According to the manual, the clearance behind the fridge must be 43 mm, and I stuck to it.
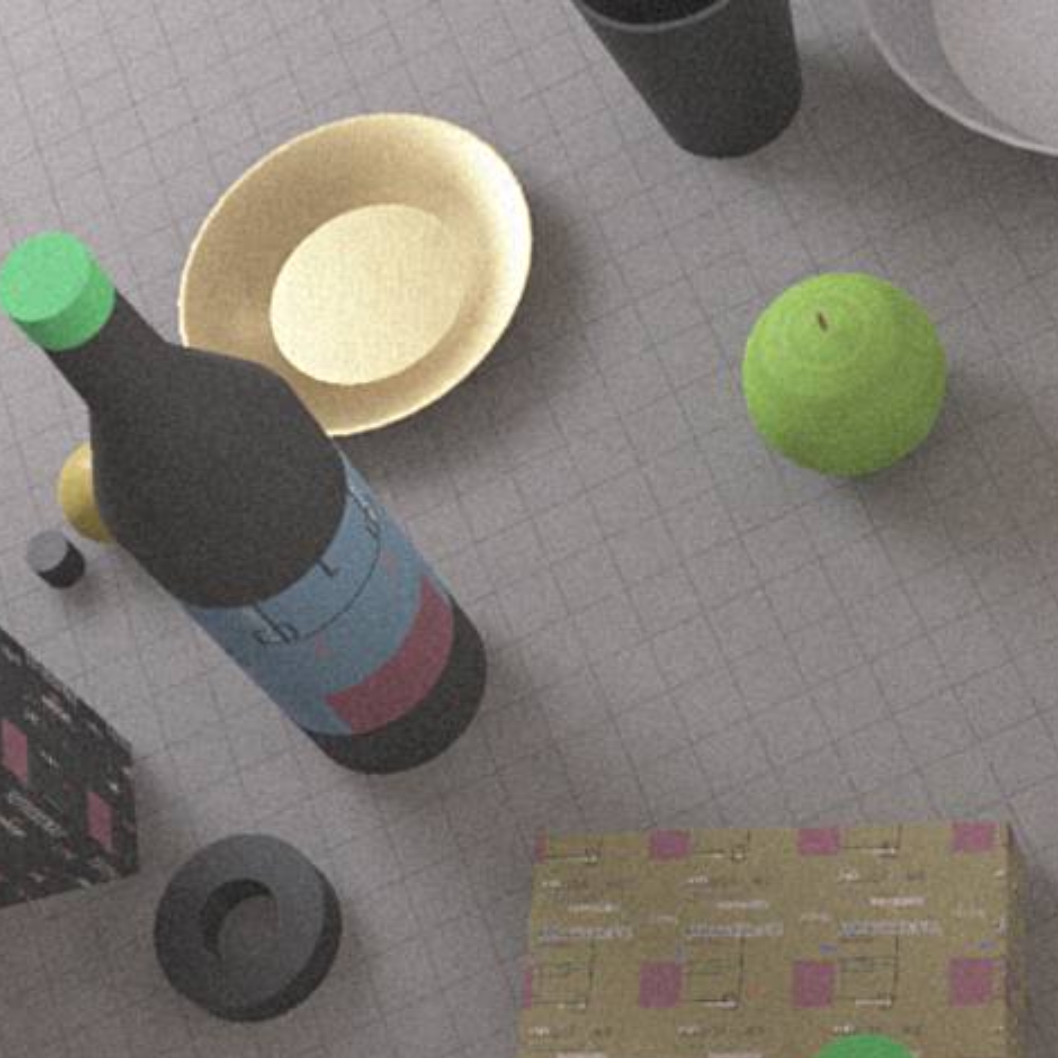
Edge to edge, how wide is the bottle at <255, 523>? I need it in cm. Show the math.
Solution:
Distance from the camera ≈ 91.9 cm
Edges: (151, 576), (315, 418)
Size in pixels = sqrt((315 - 151)^2 + (576 - 418)^2) = 228 px
Focal length ≈ 2820 px
Real size = distance from the camera * size in pixels / focal length = 91.9 * 228 / 2820 = 7.4 cm
